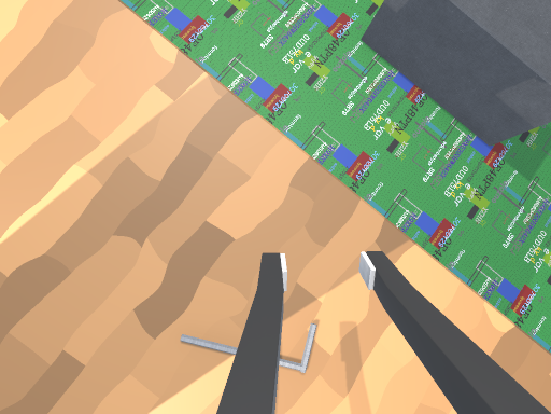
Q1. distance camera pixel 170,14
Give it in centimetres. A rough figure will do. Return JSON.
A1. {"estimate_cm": 98}

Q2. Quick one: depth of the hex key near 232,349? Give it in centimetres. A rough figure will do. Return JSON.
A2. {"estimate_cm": 20}

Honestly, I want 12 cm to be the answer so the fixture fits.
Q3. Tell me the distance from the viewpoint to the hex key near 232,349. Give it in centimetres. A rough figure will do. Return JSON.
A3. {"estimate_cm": 20}

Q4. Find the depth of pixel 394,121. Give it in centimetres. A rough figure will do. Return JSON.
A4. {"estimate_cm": 103}

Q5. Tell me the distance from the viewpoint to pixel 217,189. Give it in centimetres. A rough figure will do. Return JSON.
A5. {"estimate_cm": 21}

